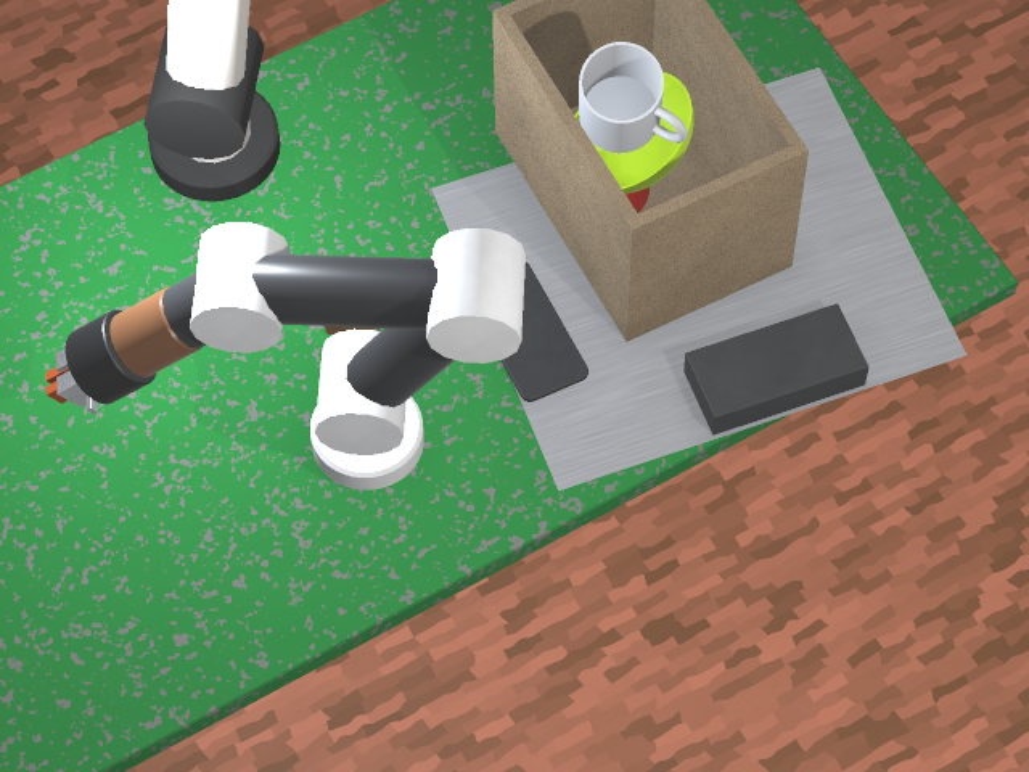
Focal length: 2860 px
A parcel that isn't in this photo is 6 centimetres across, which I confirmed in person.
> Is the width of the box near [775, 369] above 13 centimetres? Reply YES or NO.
NO
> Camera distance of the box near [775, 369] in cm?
293 centimetres
